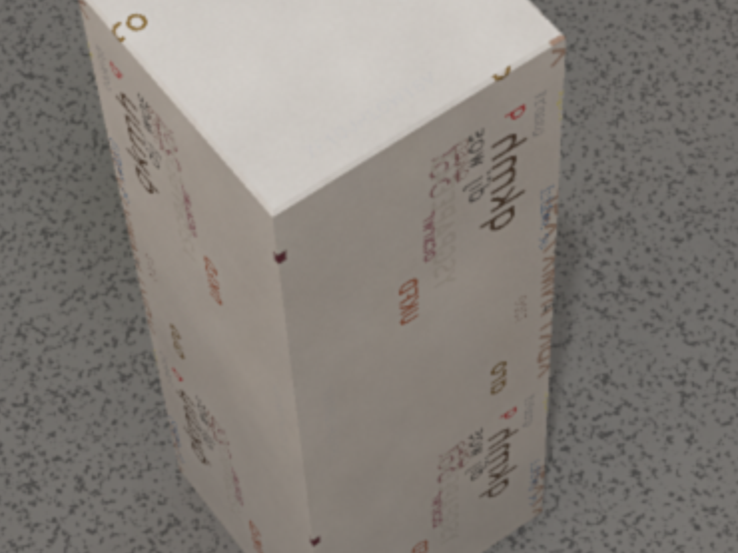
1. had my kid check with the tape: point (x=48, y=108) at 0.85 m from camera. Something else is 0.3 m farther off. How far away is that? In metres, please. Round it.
Going by the figure you gave, it's 1.15 m.
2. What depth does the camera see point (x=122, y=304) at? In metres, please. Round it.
The depth is 0.81 m.
